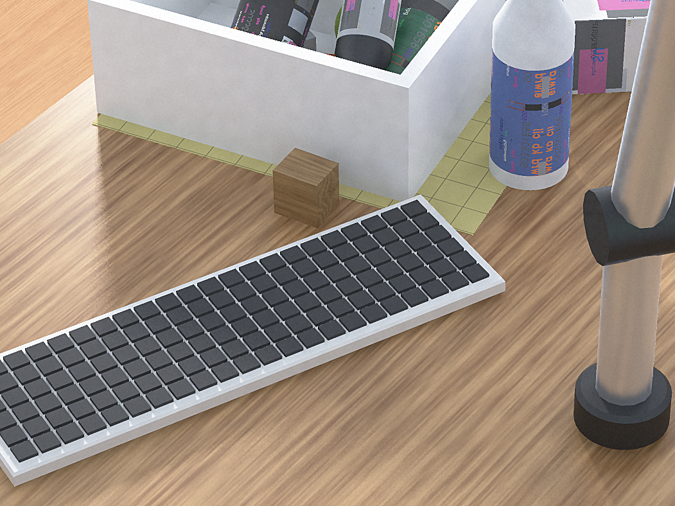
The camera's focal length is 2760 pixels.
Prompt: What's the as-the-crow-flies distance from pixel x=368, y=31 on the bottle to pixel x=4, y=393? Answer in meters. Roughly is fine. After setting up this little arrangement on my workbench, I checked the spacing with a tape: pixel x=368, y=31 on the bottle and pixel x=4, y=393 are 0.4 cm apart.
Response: Roughly 0.4 metres. The 0.4 cm figure must have the wrong number or unit.

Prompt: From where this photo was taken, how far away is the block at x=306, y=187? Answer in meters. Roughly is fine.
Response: 2.3 metres.

